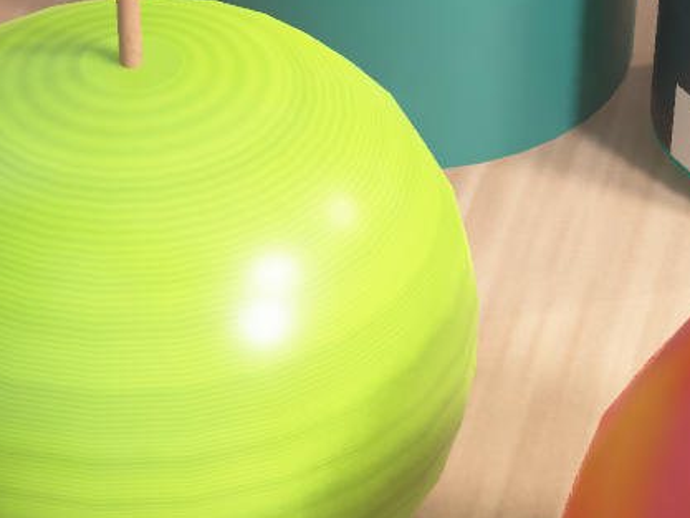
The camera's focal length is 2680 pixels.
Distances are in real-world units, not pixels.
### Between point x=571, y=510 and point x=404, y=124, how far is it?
~0.058 m

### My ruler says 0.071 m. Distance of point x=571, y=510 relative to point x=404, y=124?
0.071 m

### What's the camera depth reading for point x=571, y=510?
~0.319 m

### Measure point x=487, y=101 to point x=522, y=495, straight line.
~0.09 m

